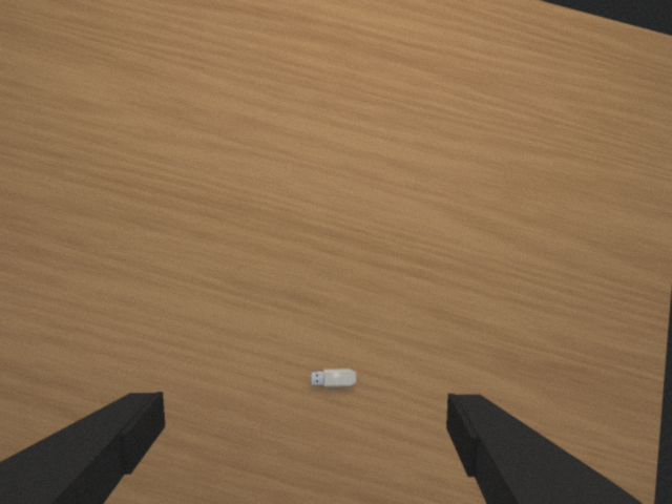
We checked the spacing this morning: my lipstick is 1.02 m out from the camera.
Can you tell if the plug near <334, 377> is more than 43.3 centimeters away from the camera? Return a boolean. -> False
